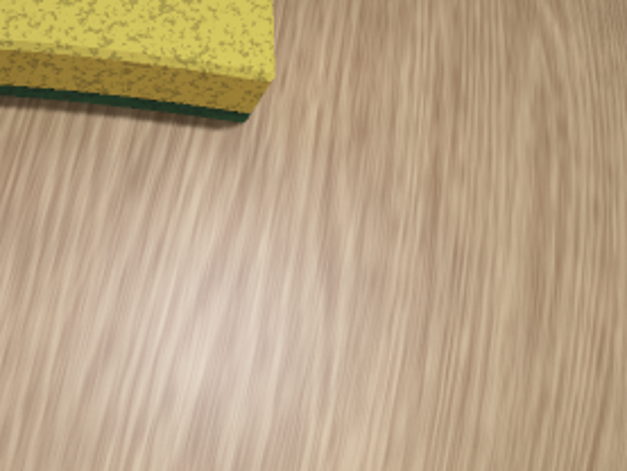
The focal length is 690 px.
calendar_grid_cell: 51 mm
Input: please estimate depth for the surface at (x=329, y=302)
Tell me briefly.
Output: Seen from the camera, the surface at (x=329, y=302) lies at a depth of 212 mm.
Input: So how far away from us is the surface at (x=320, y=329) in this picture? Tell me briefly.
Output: The z-distance from the camera to the surface at (x=320, y=329) is 208 mm.
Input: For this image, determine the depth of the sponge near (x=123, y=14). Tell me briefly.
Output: The camera is separated from the sponge near (x=123, y=14) by 183 mm.
